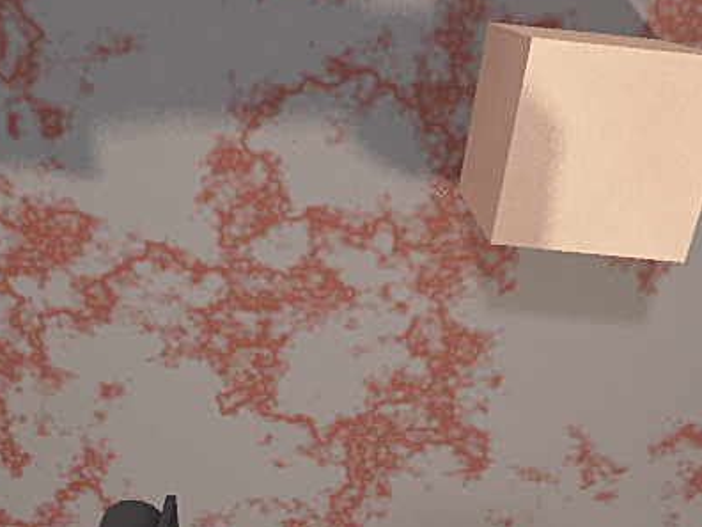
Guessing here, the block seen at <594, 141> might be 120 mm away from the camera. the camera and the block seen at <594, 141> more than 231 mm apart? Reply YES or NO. NO
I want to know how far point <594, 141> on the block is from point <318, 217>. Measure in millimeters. roughly 74 mm
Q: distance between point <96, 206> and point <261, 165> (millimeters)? roughly 45 mm
